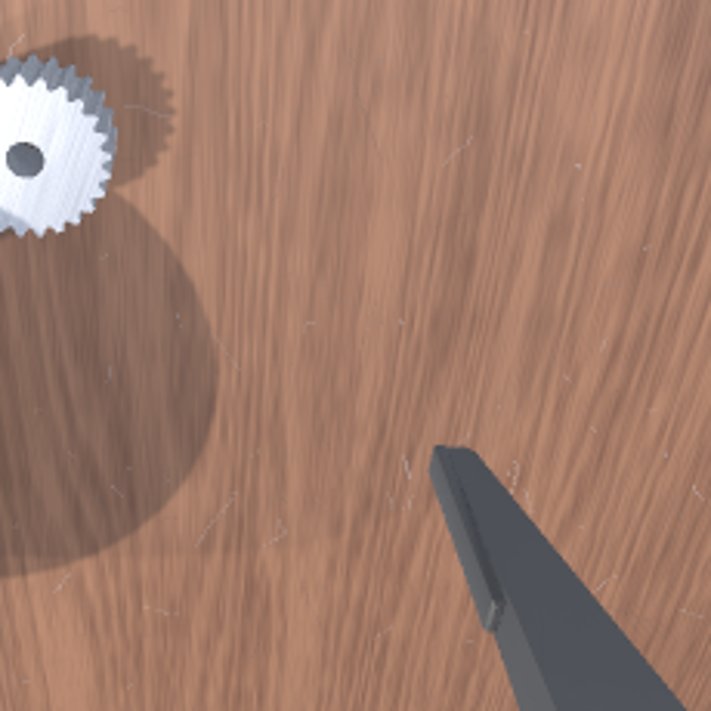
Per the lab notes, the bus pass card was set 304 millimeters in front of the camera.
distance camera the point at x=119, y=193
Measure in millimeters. 214
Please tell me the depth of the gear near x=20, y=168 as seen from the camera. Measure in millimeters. 188
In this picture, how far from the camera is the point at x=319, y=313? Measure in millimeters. 250
